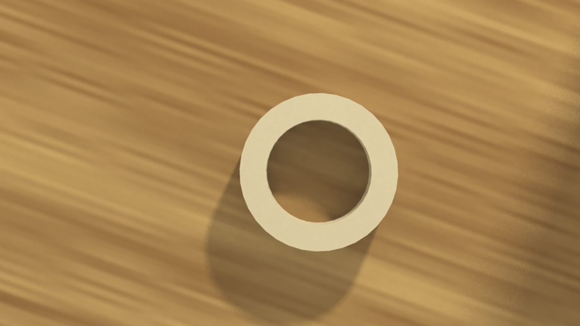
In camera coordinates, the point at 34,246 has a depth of 608 millimeters.
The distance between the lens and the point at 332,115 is 588 millimeters.
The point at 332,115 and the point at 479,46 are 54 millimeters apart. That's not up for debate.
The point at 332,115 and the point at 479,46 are 54 millimeters apart.
